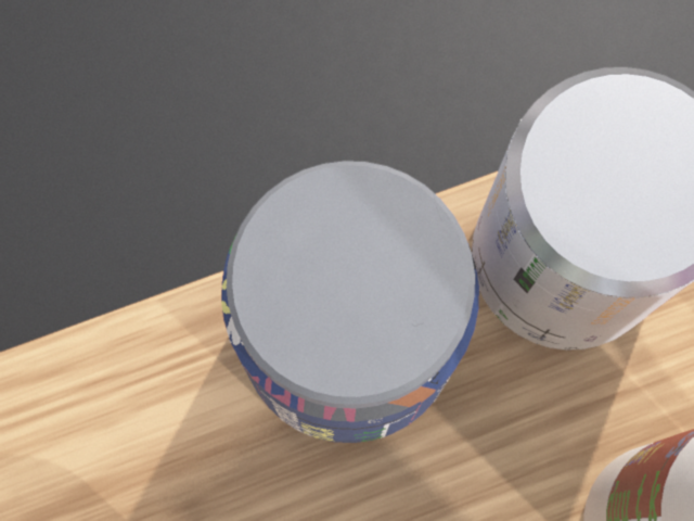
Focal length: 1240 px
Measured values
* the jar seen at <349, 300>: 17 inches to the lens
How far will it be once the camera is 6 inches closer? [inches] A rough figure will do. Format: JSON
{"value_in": 11}
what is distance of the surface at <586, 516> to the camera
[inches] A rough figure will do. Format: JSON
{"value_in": 21}
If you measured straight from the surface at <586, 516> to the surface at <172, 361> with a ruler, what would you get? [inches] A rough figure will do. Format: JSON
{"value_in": 8}
